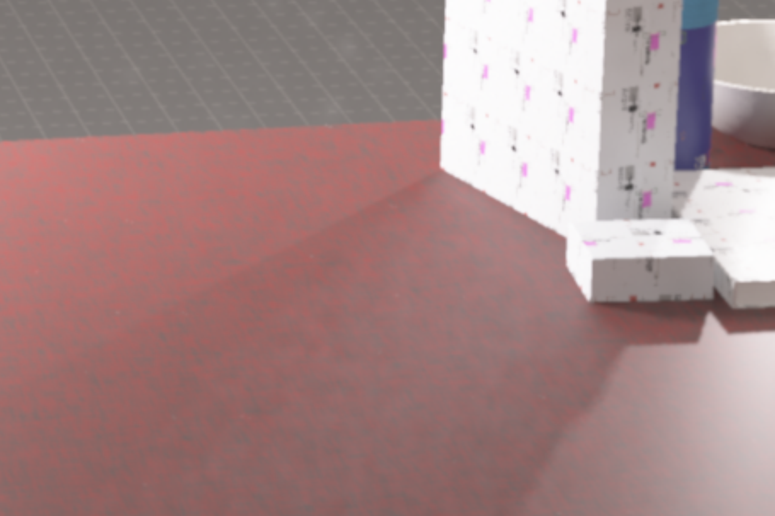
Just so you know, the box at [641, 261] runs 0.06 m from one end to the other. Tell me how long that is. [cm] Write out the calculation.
Actual span ≈ 6.0 cm (given)
Answer: 6.0 cm
